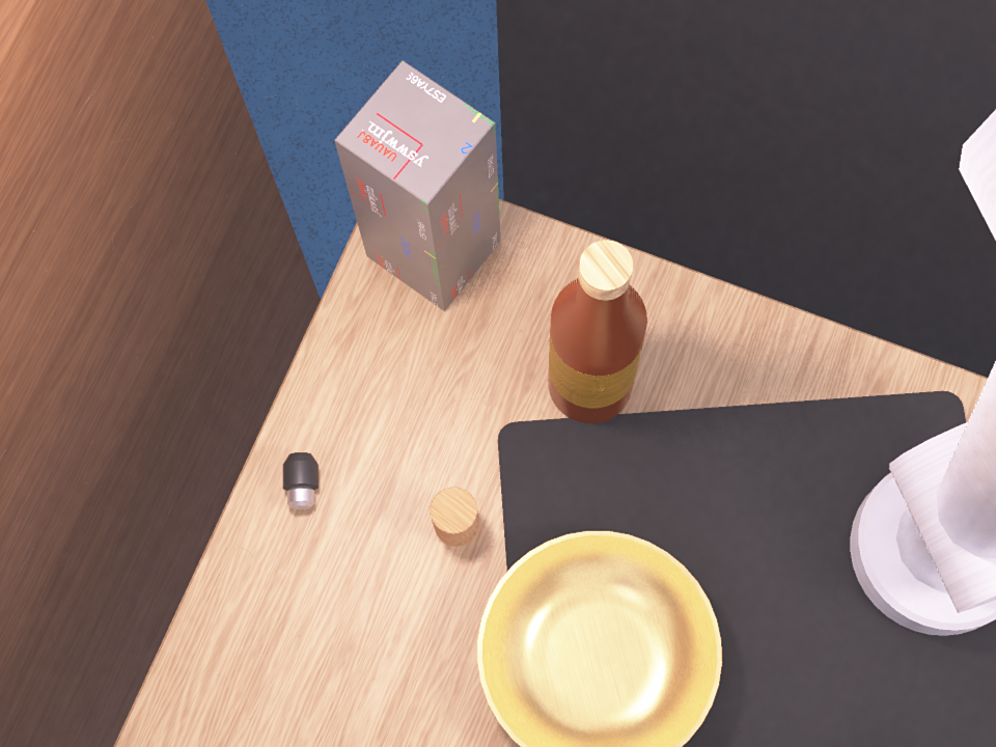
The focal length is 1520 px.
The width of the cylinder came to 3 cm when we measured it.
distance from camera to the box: 91.2 cm
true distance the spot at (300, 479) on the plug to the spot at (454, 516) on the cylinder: 11.3 cm
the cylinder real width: 3 cm
